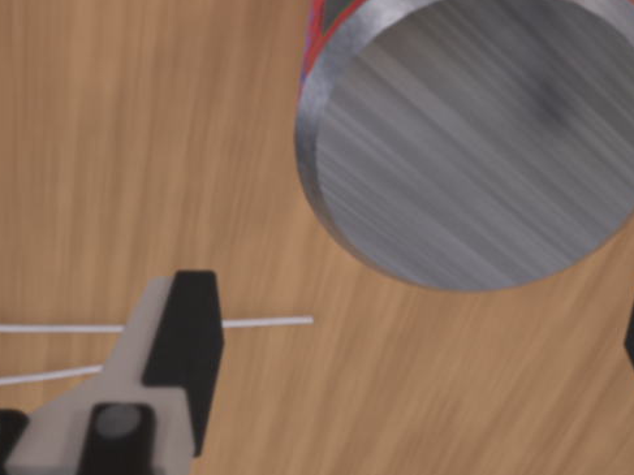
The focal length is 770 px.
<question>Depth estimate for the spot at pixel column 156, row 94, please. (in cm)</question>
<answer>About 26cm.</answer>
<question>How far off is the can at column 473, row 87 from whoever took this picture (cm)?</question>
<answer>Estimated at 12cm.</answer>
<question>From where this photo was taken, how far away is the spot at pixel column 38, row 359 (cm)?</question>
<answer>Somewhere near 33cm.</answer>
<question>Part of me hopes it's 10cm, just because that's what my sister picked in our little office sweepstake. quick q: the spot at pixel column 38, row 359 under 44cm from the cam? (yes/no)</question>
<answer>yes</answer>
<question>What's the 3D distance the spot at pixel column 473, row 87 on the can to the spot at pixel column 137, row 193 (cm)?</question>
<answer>I get 18cm.</answer>
